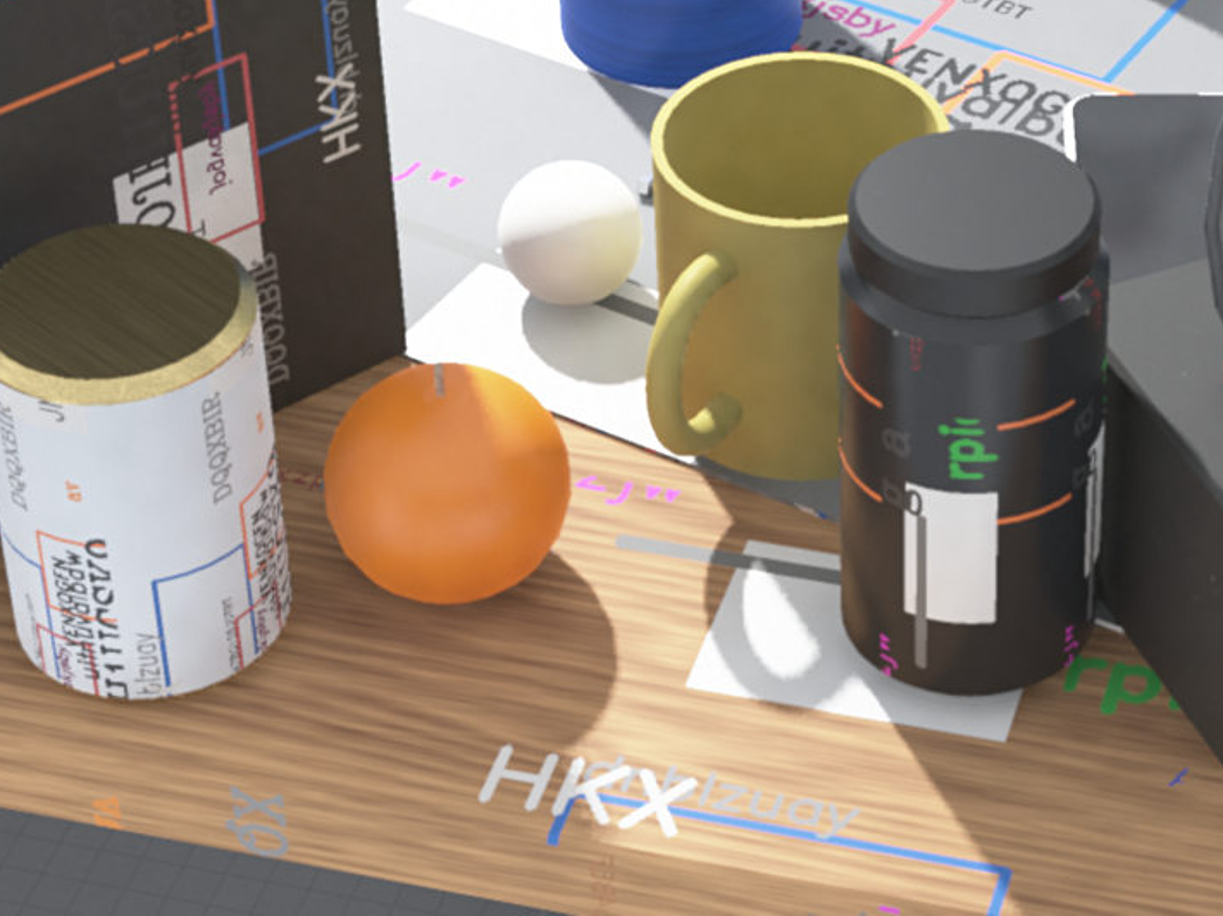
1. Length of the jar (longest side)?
roughly 15.2 cm
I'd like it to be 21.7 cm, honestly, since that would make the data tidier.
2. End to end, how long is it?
roughly 15.2 cm
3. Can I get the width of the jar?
roughly 6.7 cm
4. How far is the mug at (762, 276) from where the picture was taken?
roughly 114 cm
